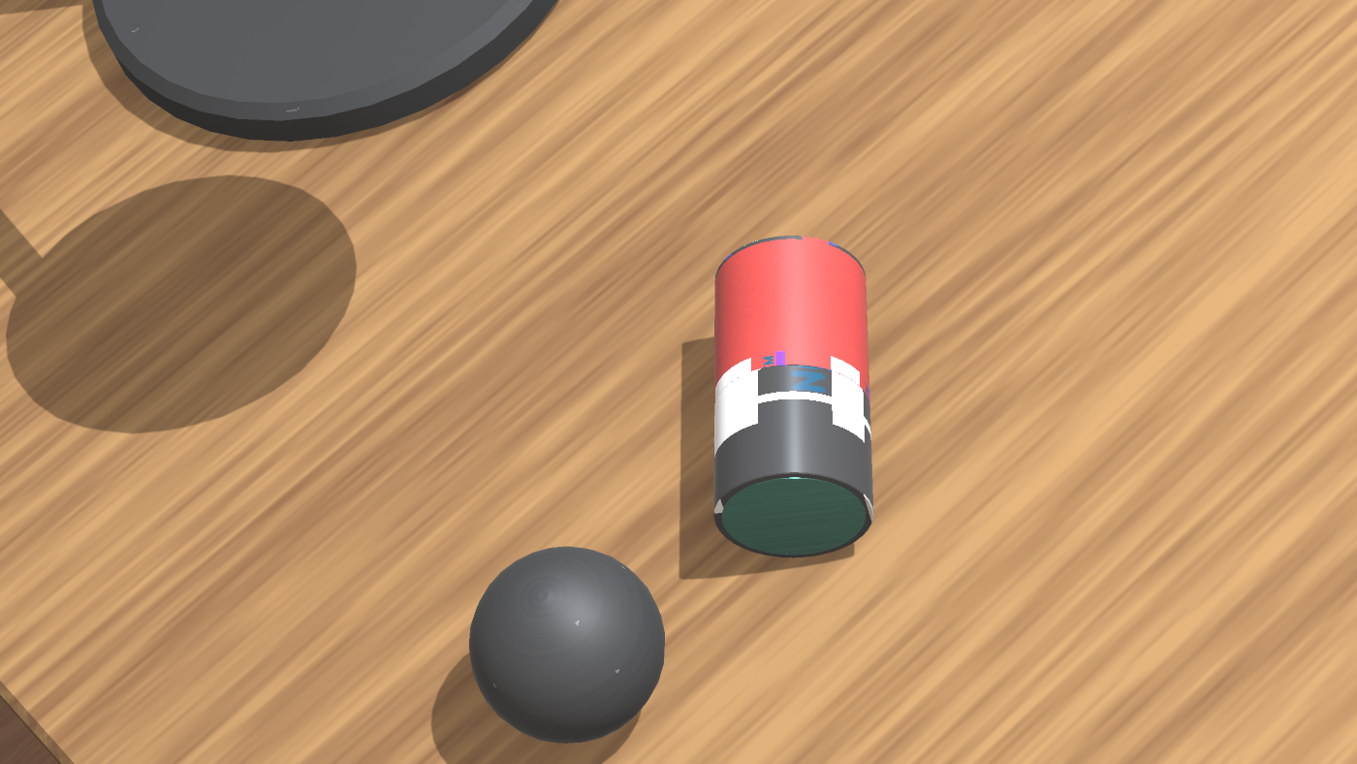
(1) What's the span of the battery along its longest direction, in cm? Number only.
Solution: 6.8
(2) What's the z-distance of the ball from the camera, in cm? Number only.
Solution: 57.3
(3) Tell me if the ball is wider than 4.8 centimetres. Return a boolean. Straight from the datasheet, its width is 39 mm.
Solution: False
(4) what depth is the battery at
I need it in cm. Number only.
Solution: 60.1
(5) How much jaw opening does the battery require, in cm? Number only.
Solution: 3.2
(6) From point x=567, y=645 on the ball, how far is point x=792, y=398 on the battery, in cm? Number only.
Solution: 7.1
